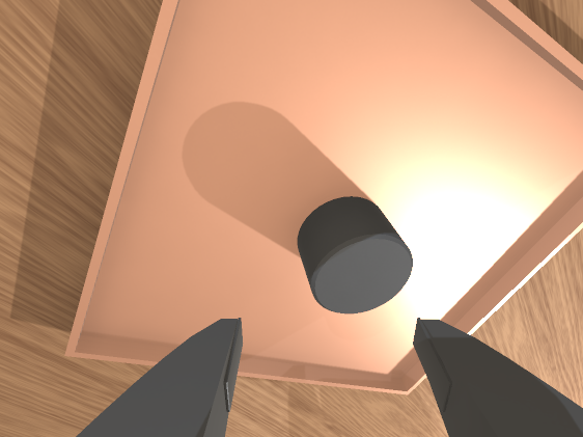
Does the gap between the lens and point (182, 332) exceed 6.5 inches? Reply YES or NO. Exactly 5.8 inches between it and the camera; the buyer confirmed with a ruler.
NO.
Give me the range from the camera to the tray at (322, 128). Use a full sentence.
The camera is separated from the tray at (322, 128) by 4.3 inches.
